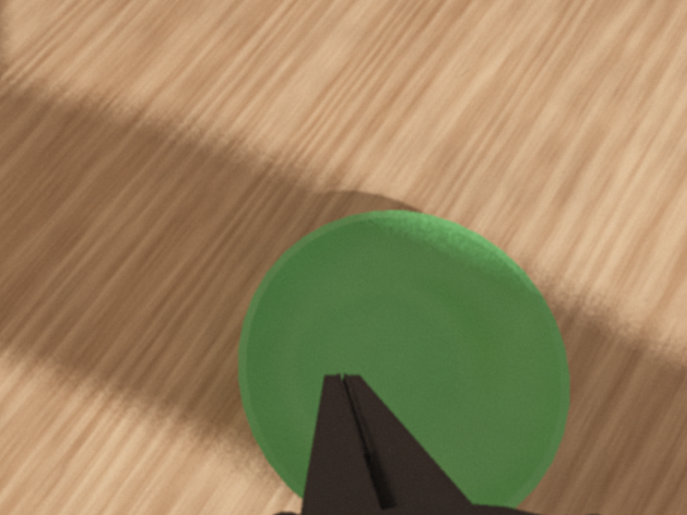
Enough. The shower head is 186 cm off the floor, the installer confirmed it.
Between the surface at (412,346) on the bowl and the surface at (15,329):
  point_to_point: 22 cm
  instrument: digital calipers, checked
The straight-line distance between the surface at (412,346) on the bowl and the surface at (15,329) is 22 cm.
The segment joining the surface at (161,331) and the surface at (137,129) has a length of 13 cm.
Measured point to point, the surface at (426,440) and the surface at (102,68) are 30 cm apart.
